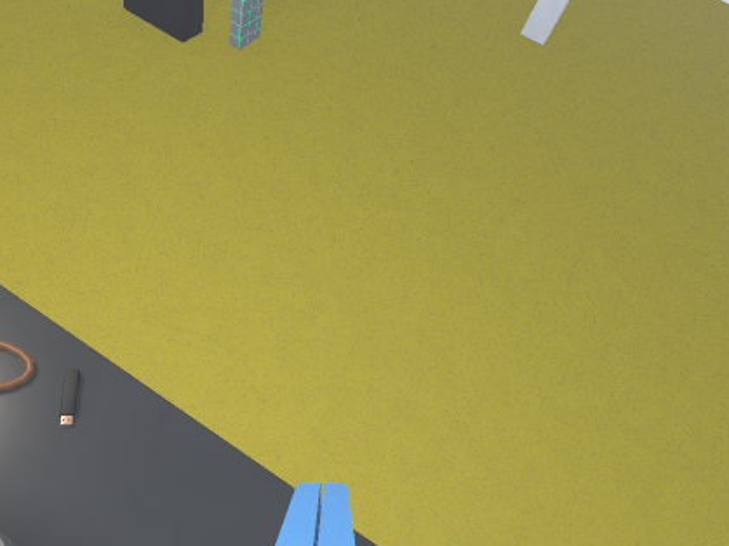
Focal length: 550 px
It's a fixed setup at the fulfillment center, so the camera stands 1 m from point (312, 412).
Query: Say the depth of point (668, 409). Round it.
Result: 1.2 m
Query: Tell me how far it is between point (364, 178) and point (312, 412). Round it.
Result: 0.7 m
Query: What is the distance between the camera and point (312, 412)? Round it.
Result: 1 m
